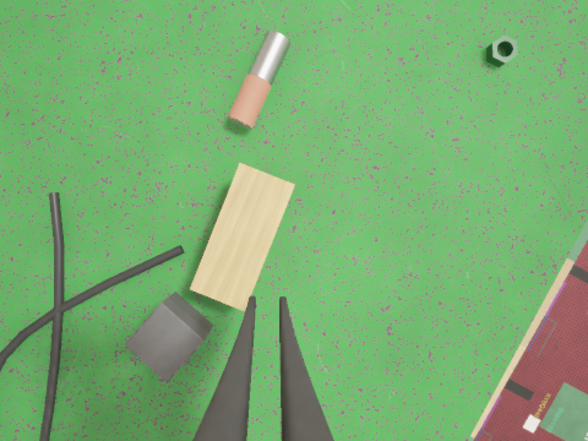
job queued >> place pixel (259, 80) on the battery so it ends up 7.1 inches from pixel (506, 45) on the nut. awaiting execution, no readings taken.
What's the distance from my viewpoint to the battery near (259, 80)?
Roughly 8 inches
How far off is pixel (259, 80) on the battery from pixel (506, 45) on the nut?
Roughly 5.3 inches
